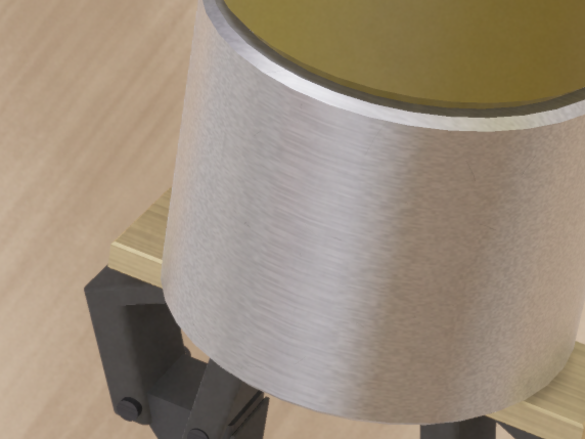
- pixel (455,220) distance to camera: 47.5 centimetres.
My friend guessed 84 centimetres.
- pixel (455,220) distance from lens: 47.5 centimetres.
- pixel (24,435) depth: 69.9 centimetres.
